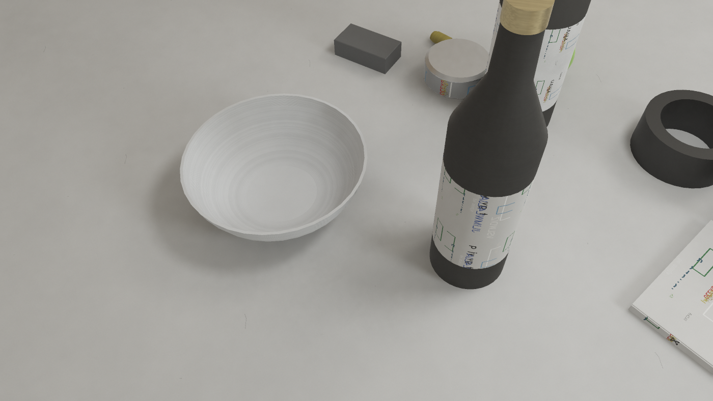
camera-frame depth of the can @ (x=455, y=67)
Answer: 71.1 centimeters
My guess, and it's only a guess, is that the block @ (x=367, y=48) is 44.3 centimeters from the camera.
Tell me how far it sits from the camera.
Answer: 75.2 centimeters
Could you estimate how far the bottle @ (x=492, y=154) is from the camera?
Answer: 41.1 centimeters
